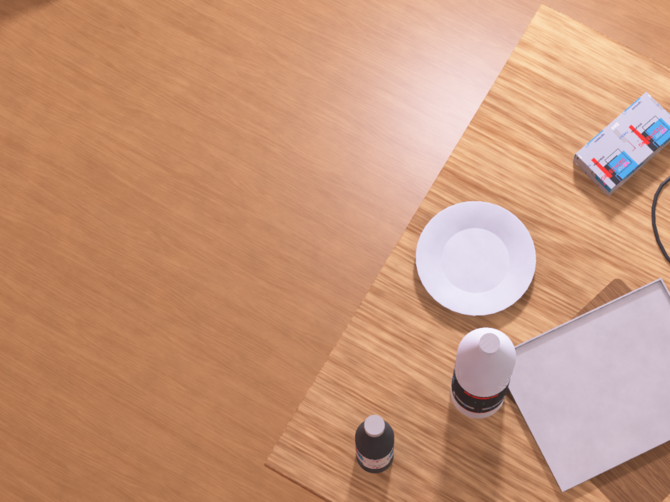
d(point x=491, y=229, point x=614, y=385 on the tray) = 0.3 m
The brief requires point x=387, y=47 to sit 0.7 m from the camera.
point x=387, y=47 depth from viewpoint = 3.9 m
